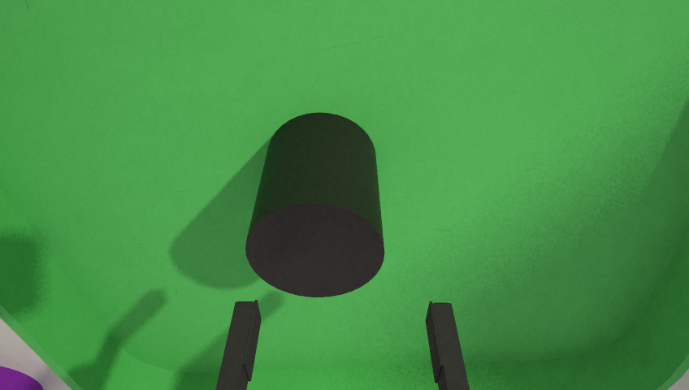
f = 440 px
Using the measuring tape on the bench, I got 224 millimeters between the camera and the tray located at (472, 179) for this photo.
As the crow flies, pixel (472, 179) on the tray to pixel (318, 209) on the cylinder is 102 millimeters.
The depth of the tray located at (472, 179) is 224 millimeters.
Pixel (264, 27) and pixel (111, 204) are 131 millimeters apart.
